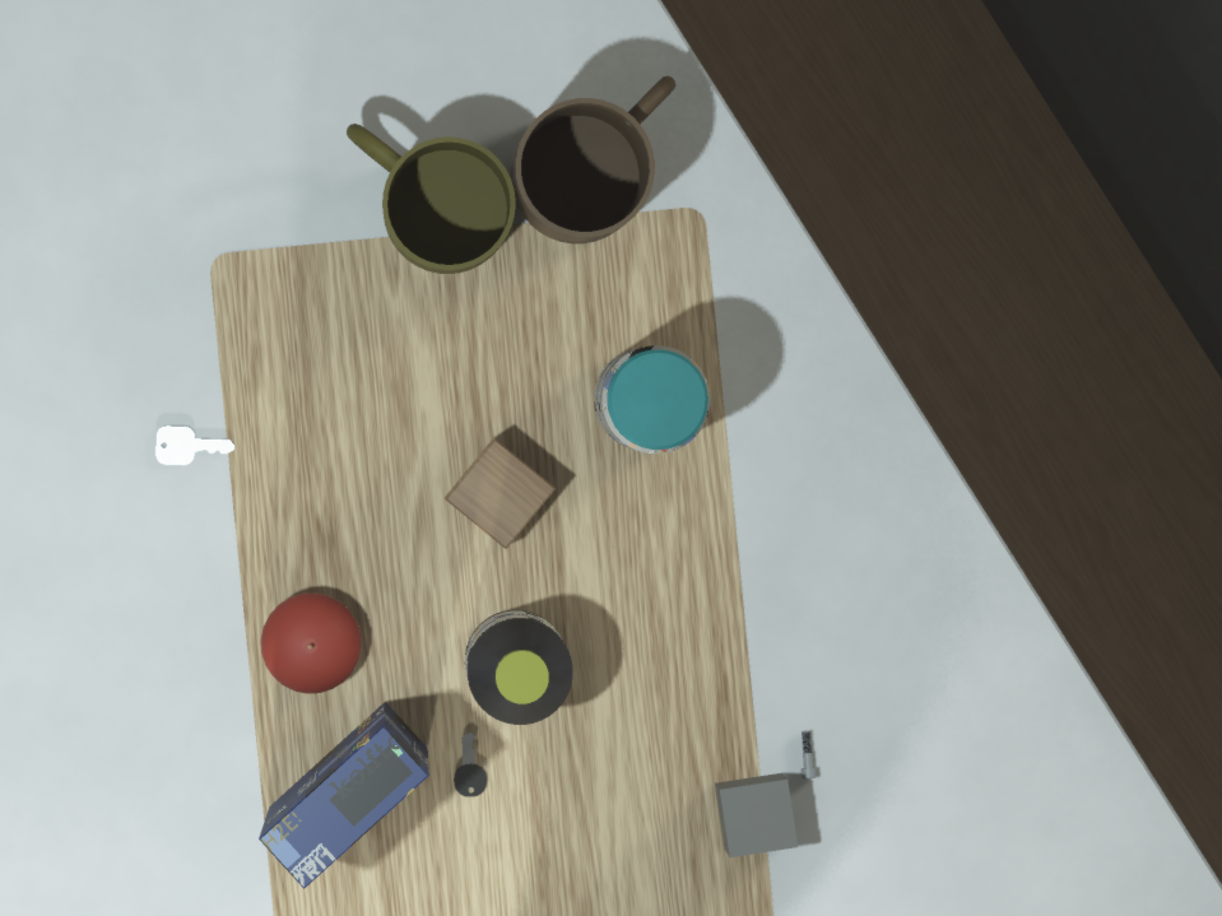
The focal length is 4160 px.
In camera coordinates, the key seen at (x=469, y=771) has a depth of 2.5 m.
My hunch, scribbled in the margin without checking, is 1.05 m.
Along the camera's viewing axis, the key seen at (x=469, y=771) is 2.5 m out.
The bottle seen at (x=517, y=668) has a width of 0.06 m.
